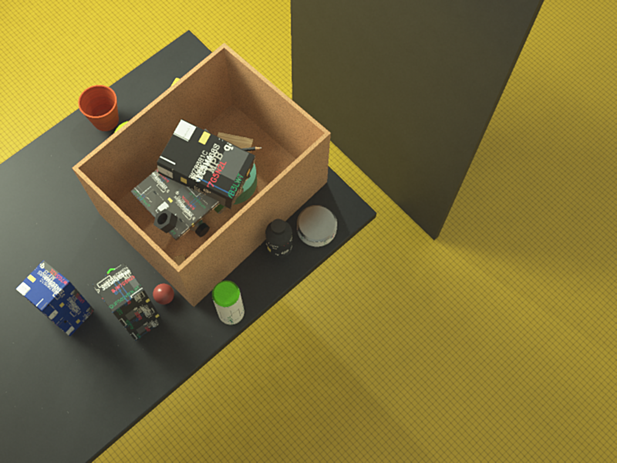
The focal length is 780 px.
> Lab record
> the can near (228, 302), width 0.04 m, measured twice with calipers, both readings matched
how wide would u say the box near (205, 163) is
0.09 m wide.
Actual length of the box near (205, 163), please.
It's 0.13 m long.
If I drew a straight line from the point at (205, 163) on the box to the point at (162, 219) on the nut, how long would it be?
I get 0.11 m.
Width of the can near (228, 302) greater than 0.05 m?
No.
